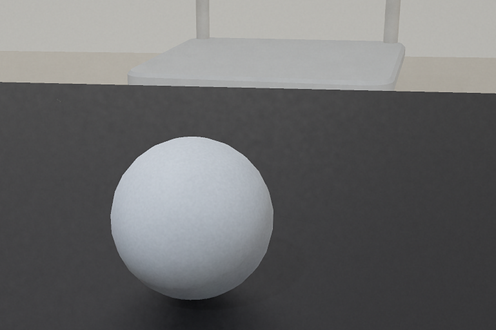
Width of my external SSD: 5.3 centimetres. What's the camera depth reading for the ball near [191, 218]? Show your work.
True size ≈ 4.1 cm
Endpoints: (134, 275), (249, 160)
Size in pixels = √((249 − 134)² + (275 − 160)²) = 163 px
Focal length ≈ 810 px
Distance from the camera = focal length × true size ÷ size in pixels = 810 × 4.1 ÷ 163 = 20.4 cm
